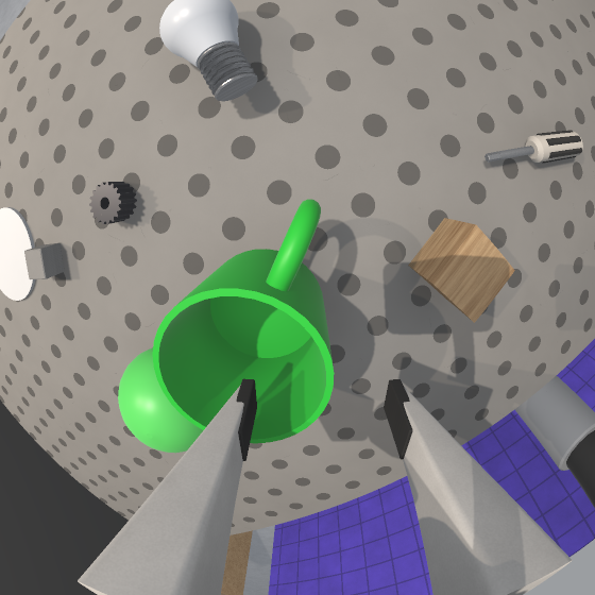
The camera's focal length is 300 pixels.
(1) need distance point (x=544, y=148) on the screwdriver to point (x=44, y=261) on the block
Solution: 0.36 metres
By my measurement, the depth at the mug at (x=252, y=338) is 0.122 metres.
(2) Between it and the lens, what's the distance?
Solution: 0.122 metres
